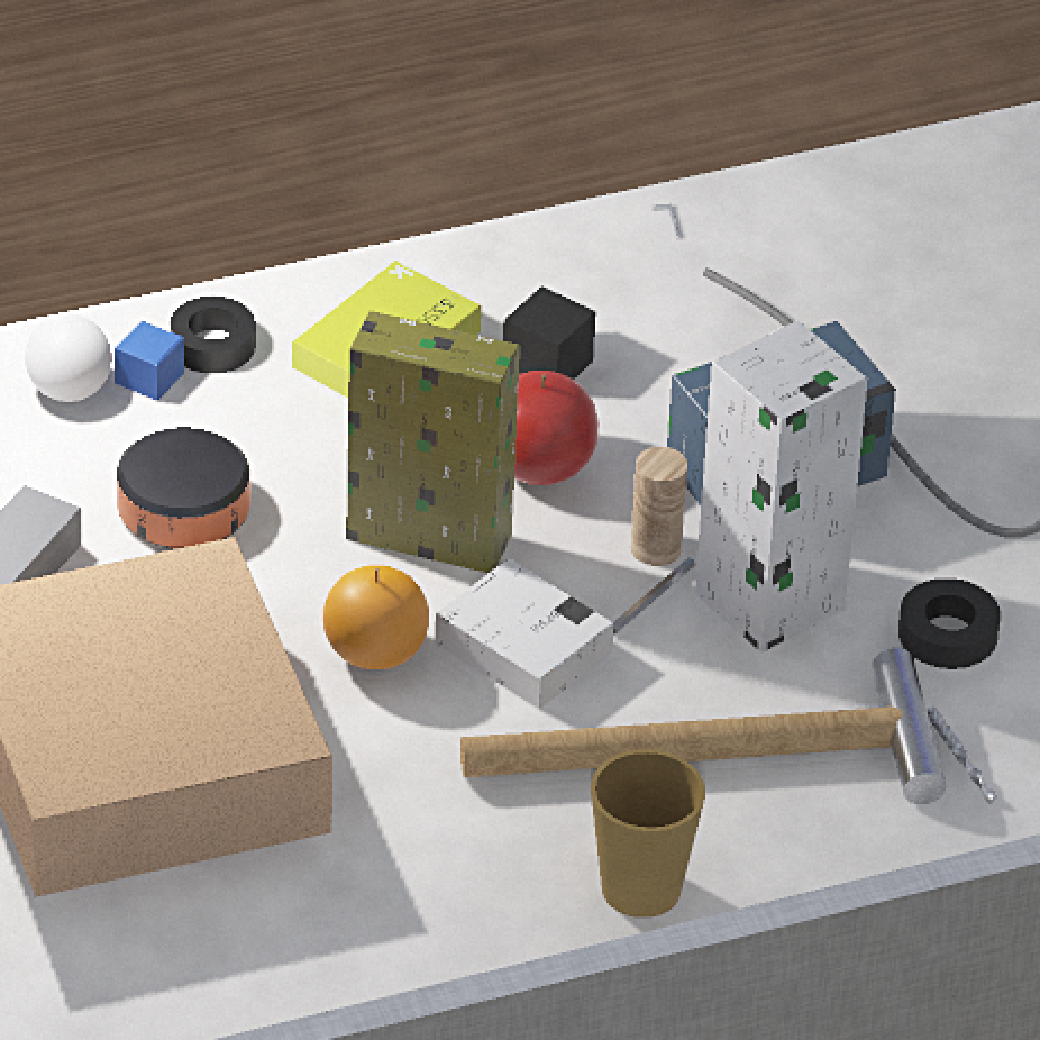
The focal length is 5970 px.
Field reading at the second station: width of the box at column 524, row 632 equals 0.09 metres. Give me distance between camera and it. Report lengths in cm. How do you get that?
Physical span = 9.0 cm (given)
Edge pixels: (461, 593), (586, 672)
Span in the image = √((586 − 461)² + (672 − 593)²) = 148 px
Distance from the camera = focal length × physical span ÷ span in the image = 5970 × 9.0 ÷ 148 = 363.0 cm
